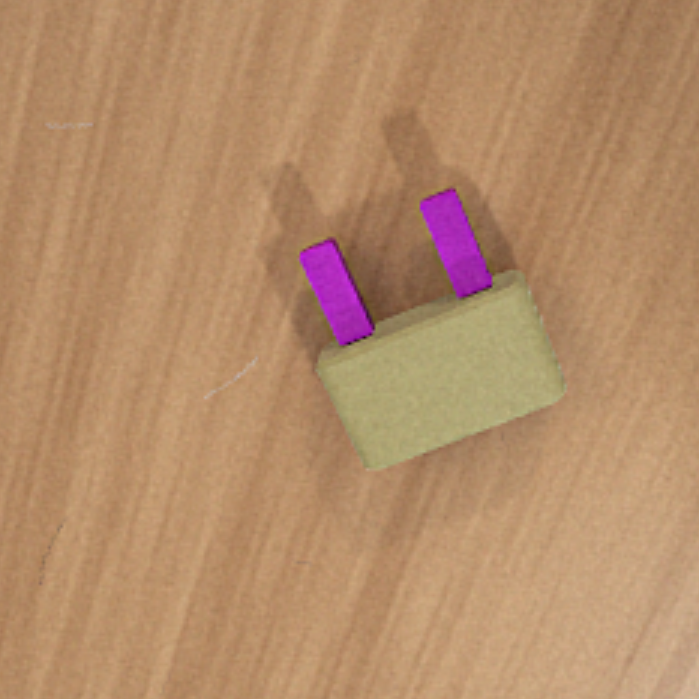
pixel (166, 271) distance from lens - 201 millimeters
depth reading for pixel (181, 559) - 219 millimeters
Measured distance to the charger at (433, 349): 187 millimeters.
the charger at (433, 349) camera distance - 187 millimeters
